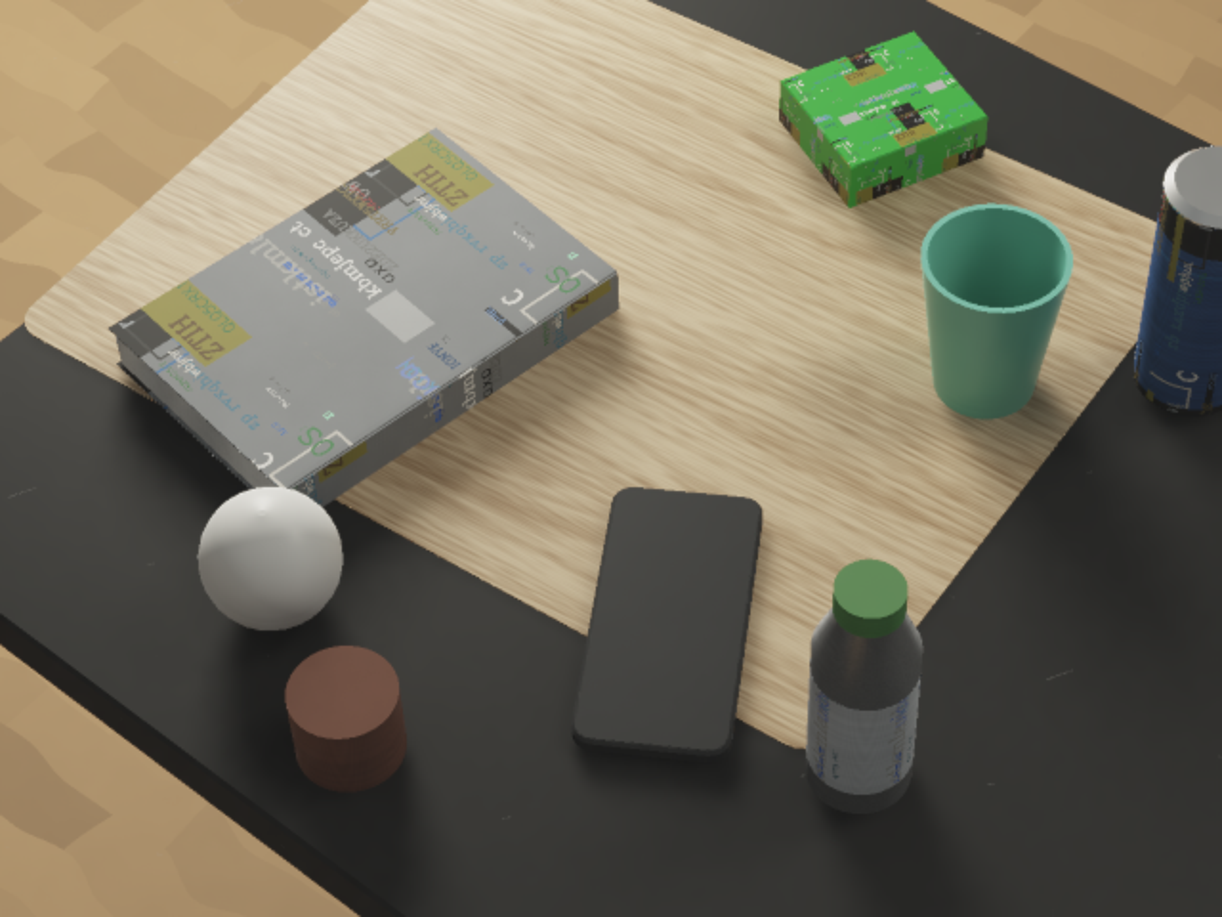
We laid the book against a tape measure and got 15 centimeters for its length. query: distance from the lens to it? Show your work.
True span ≈ 15.0 cm (from the question)
Edge pixels: (191, 433), (534, 204)
Apparent span = √((534 − 191)² + (433 − 204)²) = 412 px
Focal length ≈ 2870 px
Depth = focal length × true span / apparent span = 2870 × 15.0 / 412 = 104.5 cm
